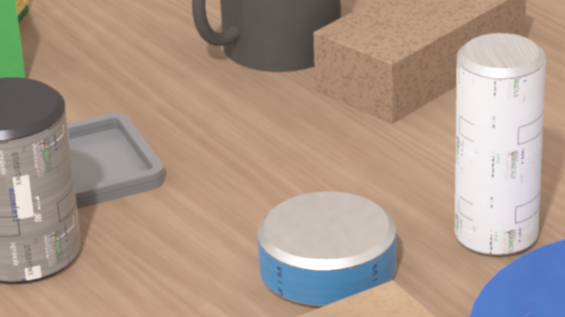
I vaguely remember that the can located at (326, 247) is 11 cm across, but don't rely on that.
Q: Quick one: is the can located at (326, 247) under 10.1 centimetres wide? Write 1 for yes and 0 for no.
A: 1
